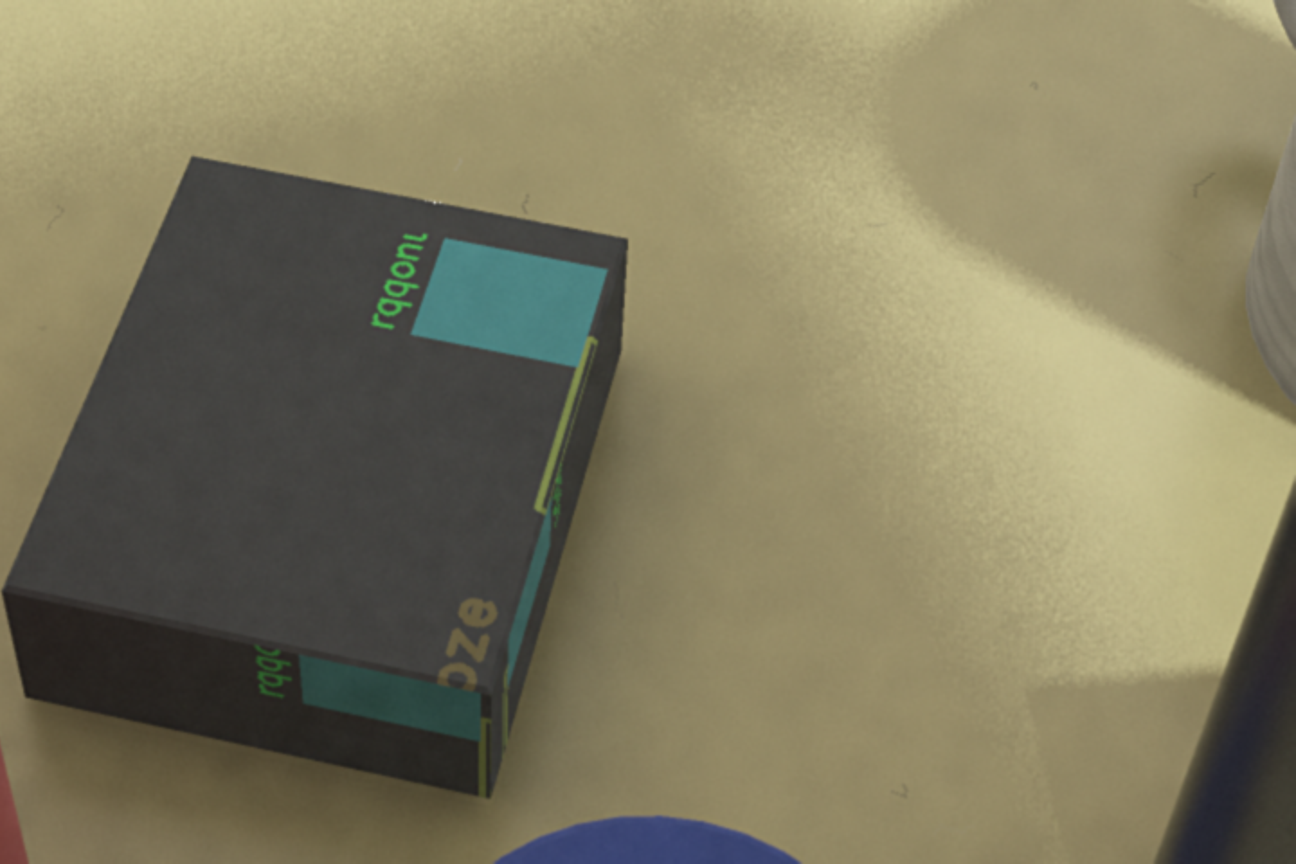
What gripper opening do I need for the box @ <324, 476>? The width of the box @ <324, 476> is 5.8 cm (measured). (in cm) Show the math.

Actual span = 5.8 cm (from the question)
No estimate is needed, so the answer is 5.8 cm.
